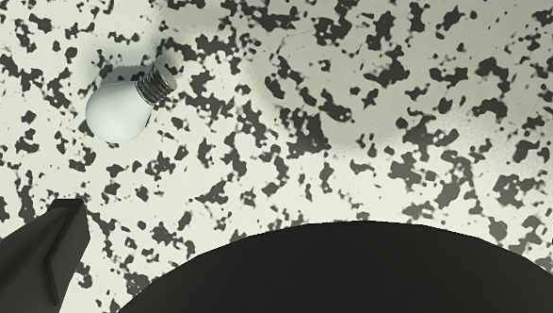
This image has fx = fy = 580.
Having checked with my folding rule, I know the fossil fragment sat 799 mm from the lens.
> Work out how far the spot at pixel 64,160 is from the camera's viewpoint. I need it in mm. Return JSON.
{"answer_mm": 254}
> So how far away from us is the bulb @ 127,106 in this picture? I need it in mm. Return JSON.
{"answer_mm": 223}
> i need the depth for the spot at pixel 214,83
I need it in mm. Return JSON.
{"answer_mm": 237}
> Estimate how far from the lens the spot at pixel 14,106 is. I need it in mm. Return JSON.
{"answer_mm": 256}
